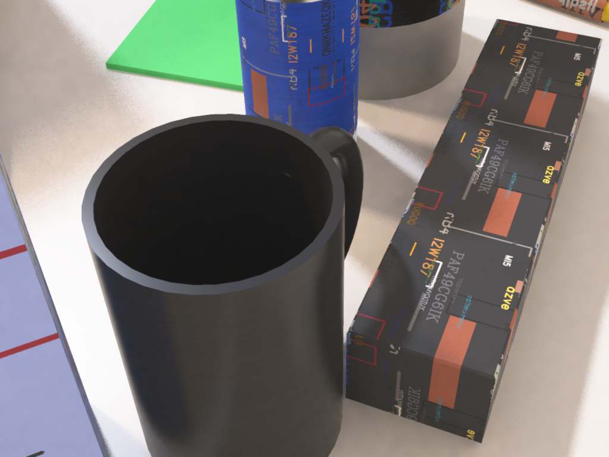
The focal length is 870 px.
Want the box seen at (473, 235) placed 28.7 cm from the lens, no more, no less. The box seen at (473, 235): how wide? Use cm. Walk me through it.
Distance ≈ 30.6 cm
Opposite edges: (410, 200), (543, 241)
Size in the image = √((543 − 410)² + (241 − 200)²) = 139 px
Physical size = distance × size in the image ÷ focal length = 30.6 × 139 ÷ 870 = 4.9 cm
